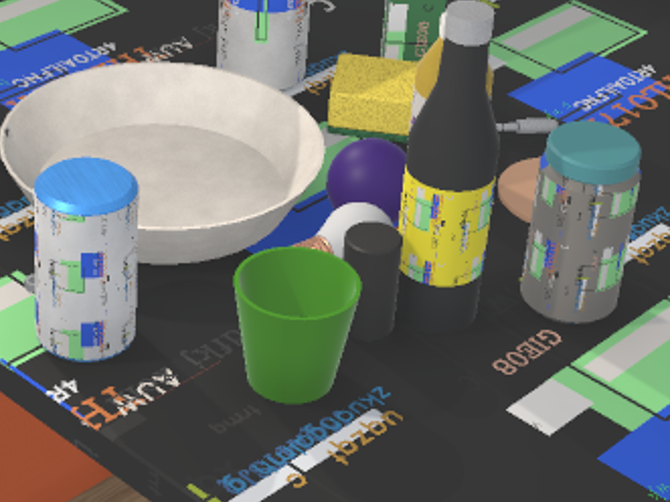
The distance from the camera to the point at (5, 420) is 208.6 centimetres.
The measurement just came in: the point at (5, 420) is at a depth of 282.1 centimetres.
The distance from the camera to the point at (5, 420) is 282.1 centimetres.
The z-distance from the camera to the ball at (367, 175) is 182.1 centimetres.
